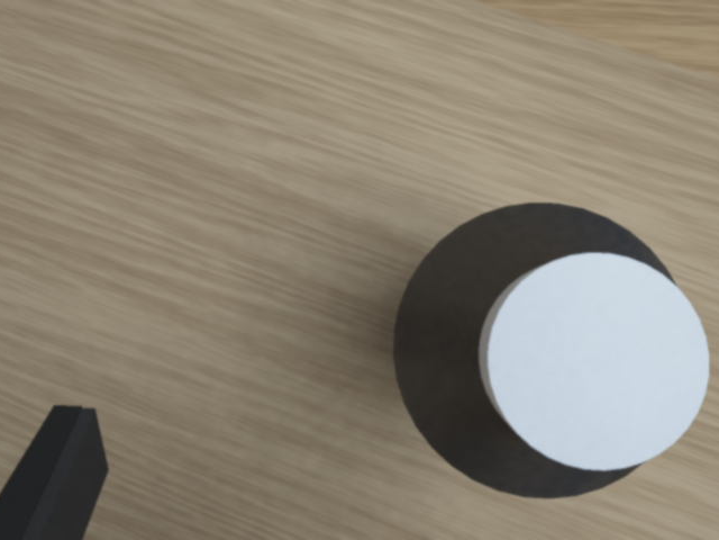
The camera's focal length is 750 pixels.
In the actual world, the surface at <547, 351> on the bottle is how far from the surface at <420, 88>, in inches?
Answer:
6.6
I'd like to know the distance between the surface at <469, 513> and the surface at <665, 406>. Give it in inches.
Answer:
6
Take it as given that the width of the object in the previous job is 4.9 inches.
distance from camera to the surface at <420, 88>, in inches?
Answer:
10
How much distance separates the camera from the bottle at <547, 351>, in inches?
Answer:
4.2
